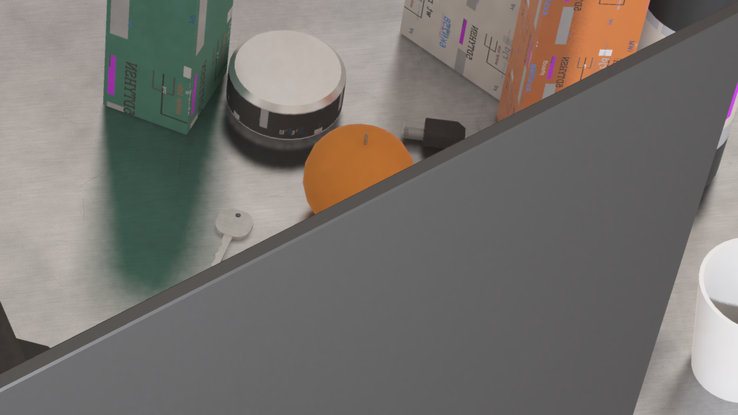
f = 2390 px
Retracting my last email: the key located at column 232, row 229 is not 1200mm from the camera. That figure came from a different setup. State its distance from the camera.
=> 1651mm
